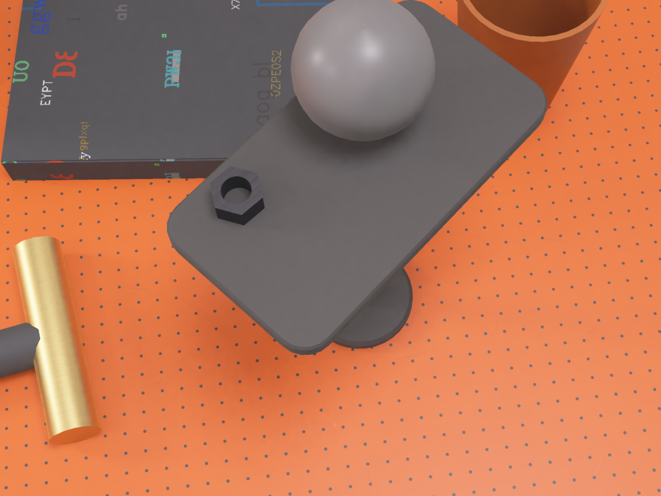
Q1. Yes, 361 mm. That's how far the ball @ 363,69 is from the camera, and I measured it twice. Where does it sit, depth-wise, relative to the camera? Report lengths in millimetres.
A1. 361 mm.

